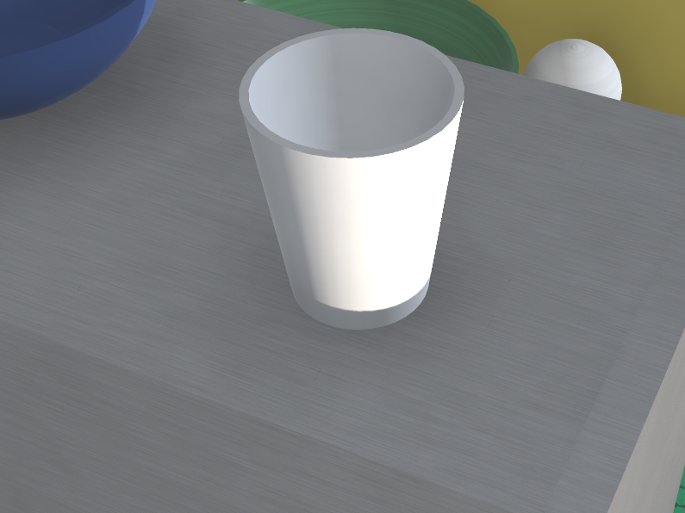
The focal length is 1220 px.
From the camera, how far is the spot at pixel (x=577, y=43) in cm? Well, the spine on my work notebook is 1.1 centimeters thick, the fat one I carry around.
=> 66.3 centimeters
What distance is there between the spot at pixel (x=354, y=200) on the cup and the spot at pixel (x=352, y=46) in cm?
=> 6.5 centimeters
